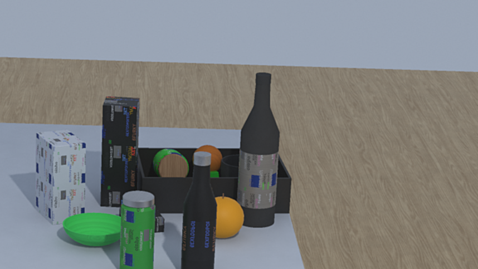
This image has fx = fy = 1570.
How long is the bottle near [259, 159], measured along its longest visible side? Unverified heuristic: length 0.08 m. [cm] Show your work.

Distance from the camera ≈ 304.5 cm
Edges: (254, 227), (263, 72)
Apparent span = √((263 − 254)² + (227 − 72)²) = 155 px
Physical span = distance from the camera × apparent span / focal length = 304.5 × 155 / 1570 = 30.1 cm
